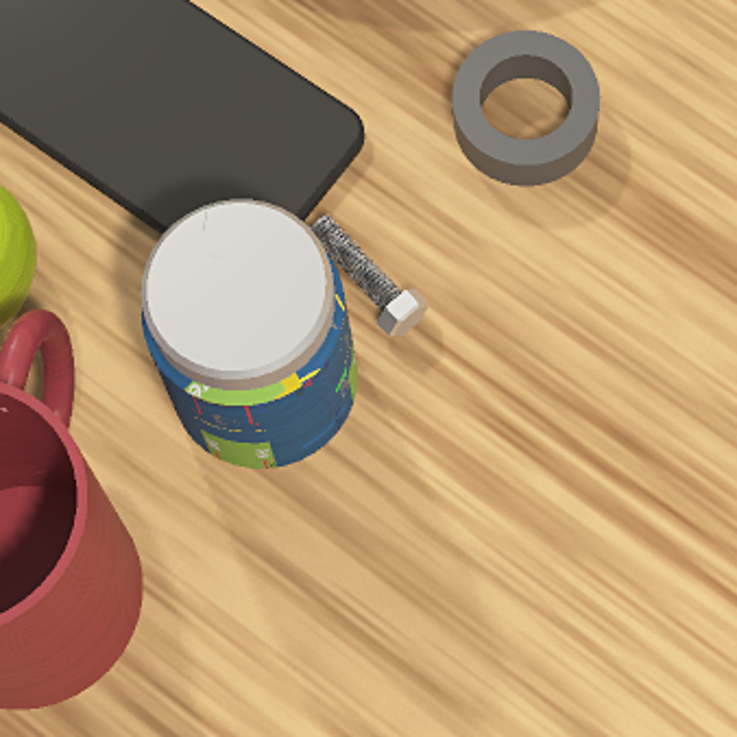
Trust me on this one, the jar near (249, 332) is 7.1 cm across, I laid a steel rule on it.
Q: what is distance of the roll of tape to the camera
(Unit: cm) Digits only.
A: 97.1
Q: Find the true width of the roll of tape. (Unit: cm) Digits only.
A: 5.8
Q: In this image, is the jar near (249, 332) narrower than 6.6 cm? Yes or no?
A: no
